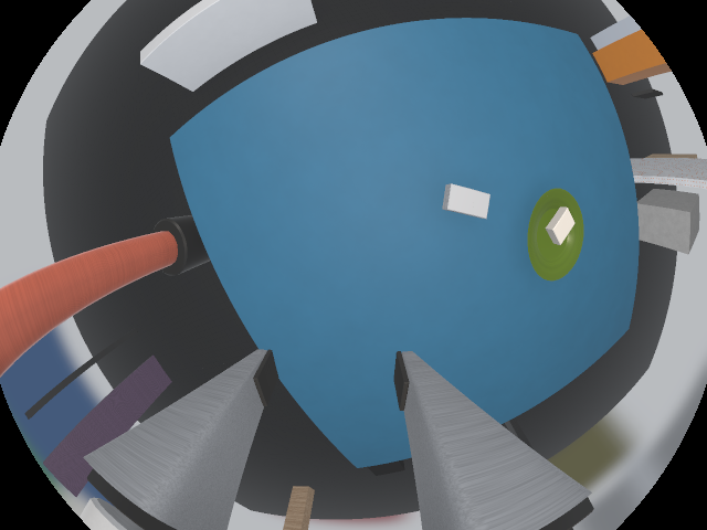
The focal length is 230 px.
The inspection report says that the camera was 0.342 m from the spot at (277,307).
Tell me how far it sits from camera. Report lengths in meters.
0.342
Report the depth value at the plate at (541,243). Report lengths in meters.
0.294
